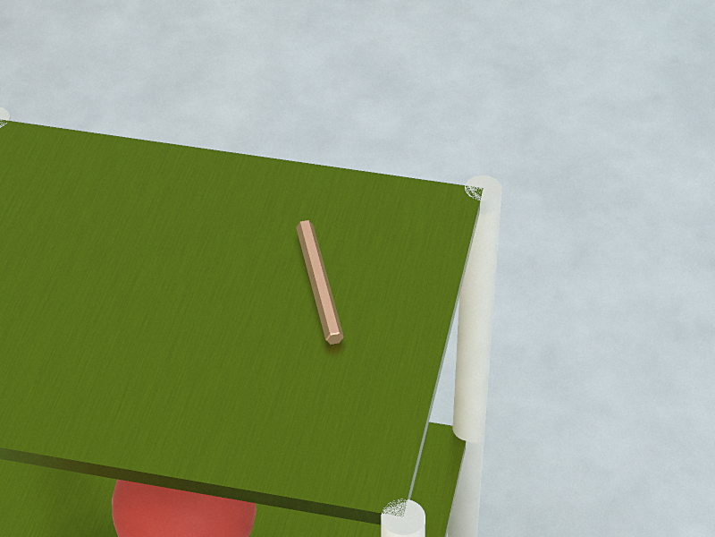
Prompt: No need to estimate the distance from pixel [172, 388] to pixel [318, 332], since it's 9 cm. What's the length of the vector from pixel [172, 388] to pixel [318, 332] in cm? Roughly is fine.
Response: 9 cm

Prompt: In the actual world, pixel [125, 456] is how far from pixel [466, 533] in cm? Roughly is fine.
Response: 45 cm

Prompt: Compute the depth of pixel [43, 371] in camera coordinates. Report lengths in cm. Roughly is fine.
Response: 98 cm

